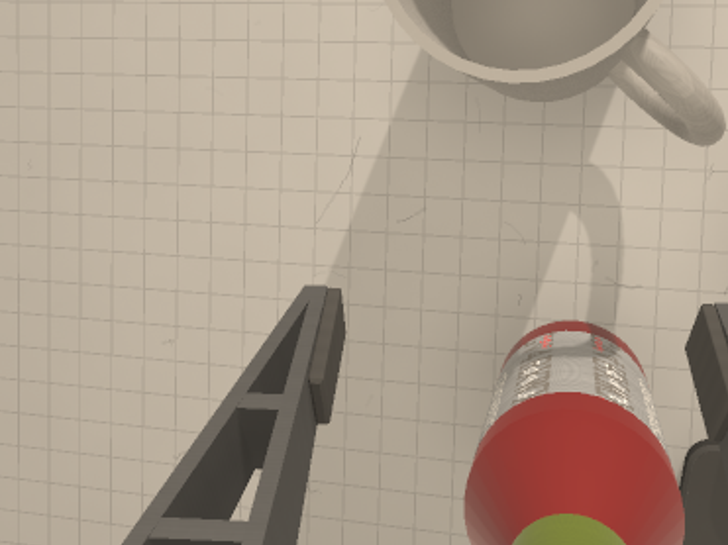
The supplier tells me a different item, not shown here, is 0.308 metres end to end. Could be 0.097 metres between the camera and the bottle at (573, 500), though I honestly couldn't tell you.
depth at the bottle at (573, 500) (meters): 0.172
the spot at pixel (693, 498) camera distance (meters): 0.267
